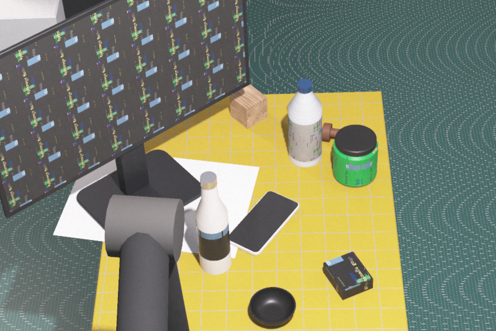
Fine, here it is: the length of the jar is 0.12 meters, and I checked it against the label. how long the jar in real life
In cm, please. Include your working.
Physical size = 12.0 cm, as given
Answer: 12.0 cm
